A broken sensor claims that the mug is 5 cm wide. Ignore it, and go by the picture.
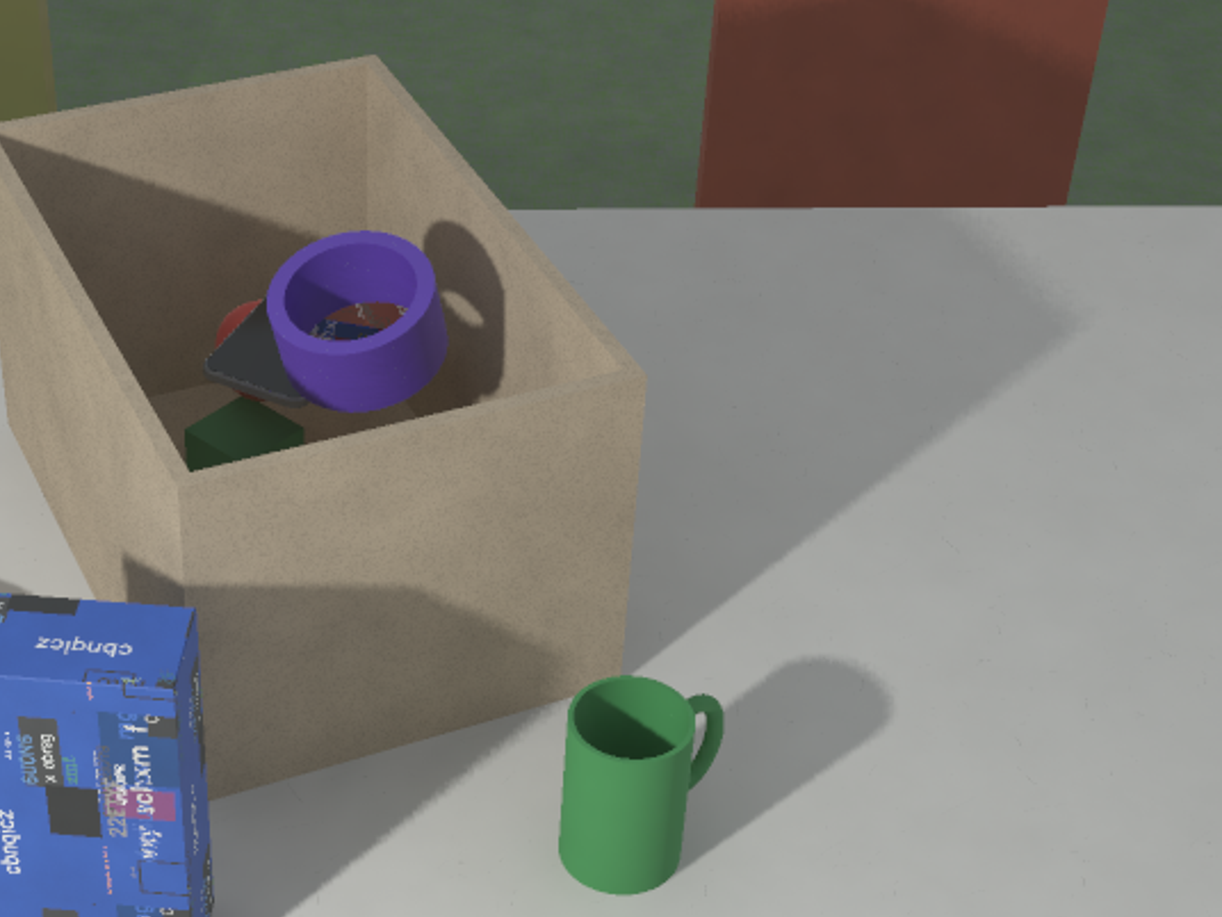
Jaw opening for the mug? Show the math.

Depth ~ 127.2 cm
Opposite edges: (563, 767), (686, 802)
Apparent size = sqrt((686 - 563)**2 + (802 - 767)**2) = 128 px
Focal length ~ 2450 px
True size = depth * apparent size / focal length = 127.2 * 128 / 2450 = 6.6 cm
